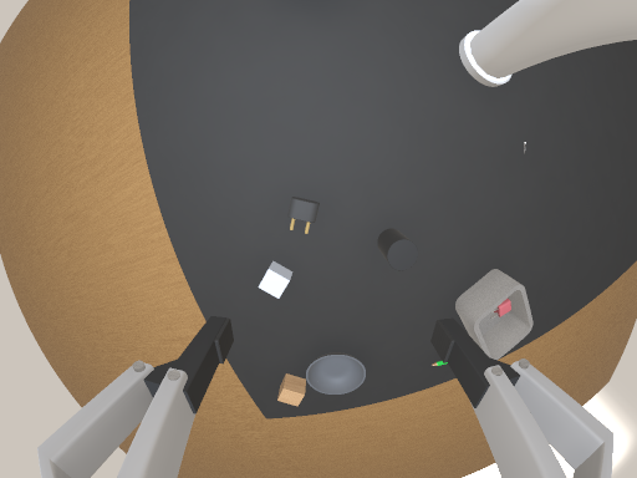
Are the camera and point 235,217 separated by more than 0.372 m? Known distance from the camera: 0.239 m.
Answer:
nope
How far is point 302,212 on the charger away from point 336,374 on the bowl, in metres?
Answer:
approx. 0.205 m
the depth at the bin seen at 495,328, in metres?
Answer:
approx. 0.259 m
